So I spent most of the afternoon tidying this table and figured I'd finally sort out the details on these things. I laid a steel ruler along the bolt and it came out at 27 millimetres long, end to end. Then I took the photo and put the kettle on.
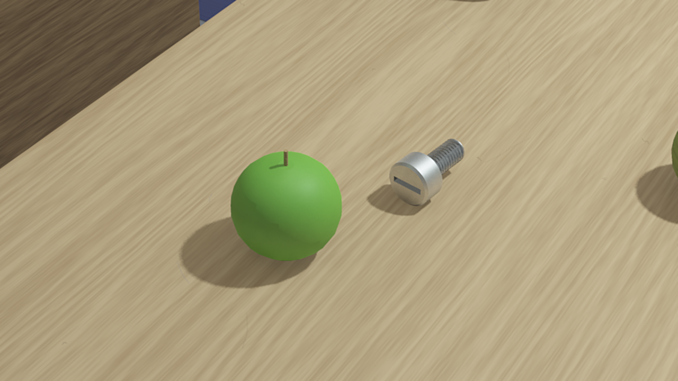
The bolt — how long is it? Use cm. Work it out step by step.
Actual size: about 2.7 cm (given)
No estimate is needed, so the answer is 2.7 cm.
